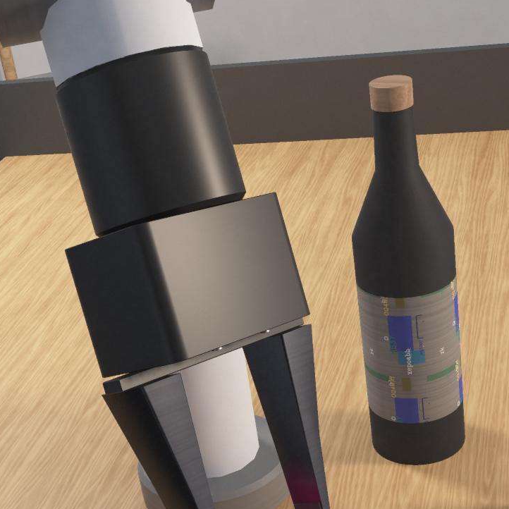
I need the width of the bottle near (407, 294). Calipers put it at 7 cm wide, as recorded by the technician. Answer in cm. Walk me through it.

Actual span = 7.0 cm (your figure)
Answer: 7.0 cm
